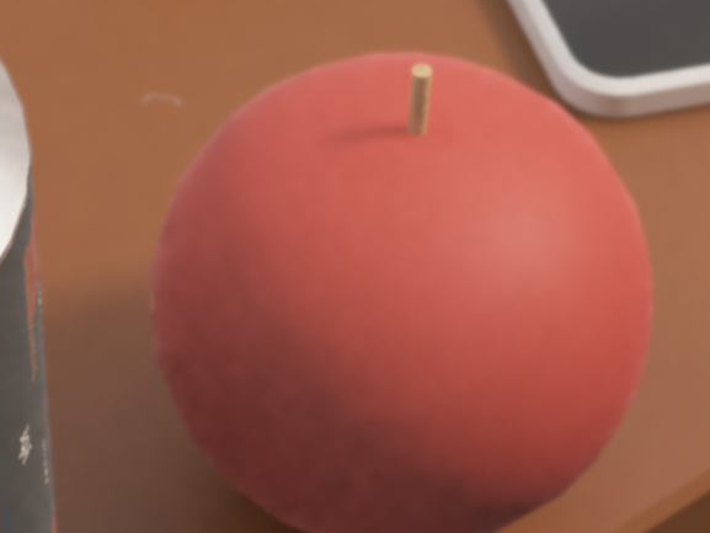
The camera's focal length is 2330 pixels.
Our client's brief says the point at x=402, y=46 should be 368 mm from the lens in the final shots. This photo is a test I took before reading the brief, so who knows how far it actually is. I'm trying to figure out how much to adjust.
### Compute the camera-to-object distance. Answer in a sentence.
The z-distance from the camera to the point at x=402, y=46 is 410 mm.

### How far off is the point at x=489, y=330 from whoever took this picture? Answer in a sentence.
The point at x=489, y=330 is at a depth of 291 mm.

